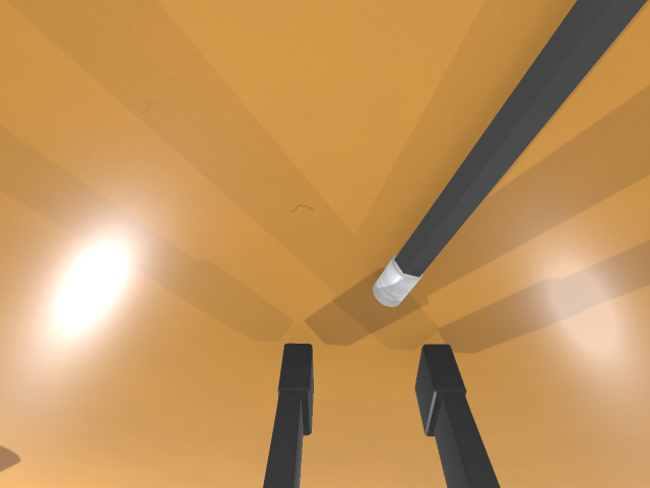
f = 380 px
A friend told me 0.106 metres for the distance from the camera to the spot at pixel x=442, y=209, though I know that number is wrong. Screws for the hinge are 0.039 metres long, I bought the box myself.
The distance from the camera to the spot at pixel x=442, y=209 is 0.066 metres.
